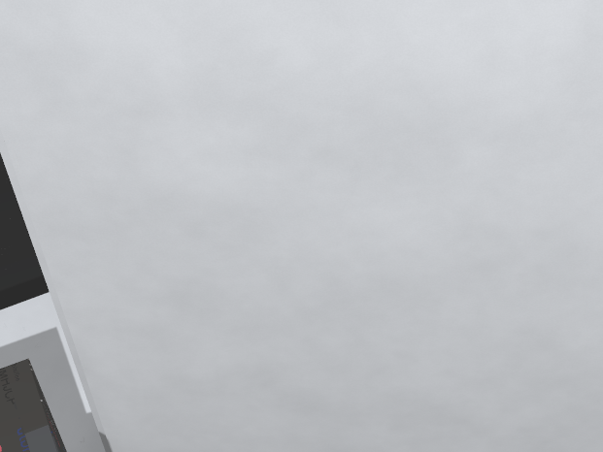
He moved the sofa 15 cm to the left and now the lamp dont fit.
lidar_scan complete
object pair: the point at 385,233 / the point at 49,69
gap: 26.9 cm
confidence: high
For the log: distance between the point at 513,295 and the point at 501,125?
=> 19 cm
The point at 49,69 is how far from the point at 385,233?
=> 26.9 cm
